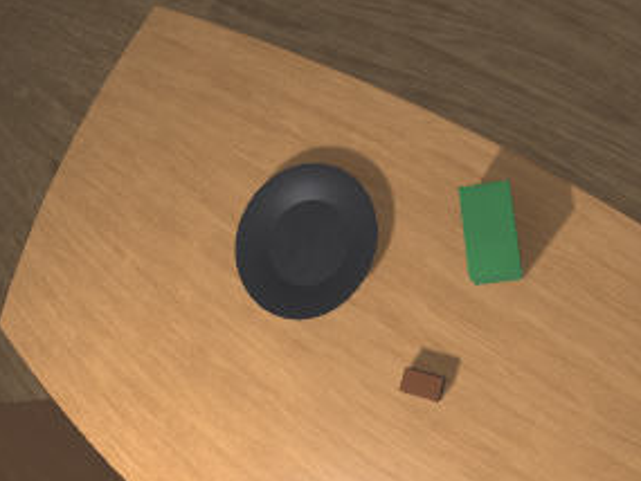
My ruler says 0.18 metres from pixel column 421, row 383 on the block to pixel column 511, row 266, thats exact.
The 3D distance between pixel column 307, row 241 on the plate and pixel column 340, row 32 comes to 1.517 metres.
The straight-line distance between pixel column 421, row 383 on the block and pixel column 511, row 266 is 0.18 metres.
